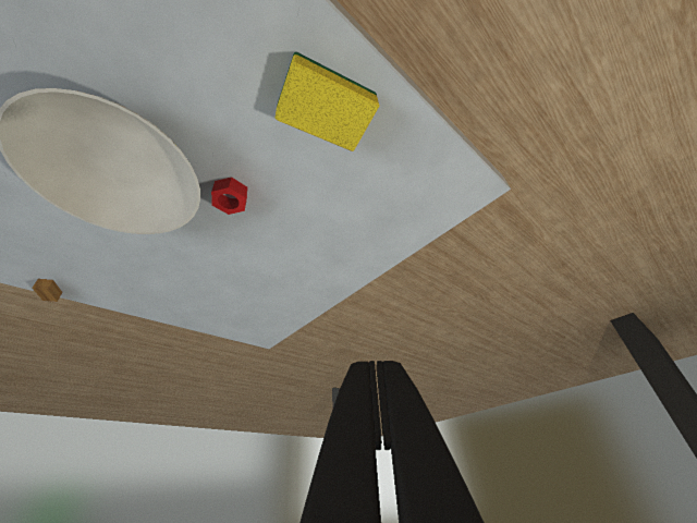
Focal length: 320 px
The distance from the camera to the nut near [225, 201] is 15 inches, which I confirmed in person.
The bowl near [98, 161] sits 13.2 inches from the camera.
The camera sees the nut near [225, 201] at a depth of 15 inches.
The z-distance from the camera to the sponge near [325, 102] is 11 inches.
